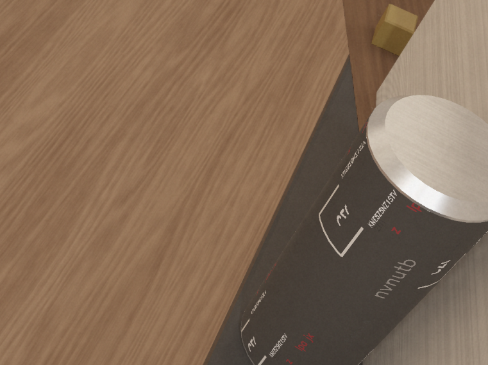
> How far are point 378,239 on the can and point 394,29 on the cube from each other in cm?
They're about 27.8 cm apart.
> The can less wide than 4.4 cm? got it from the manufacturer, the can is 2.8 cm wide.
Yes
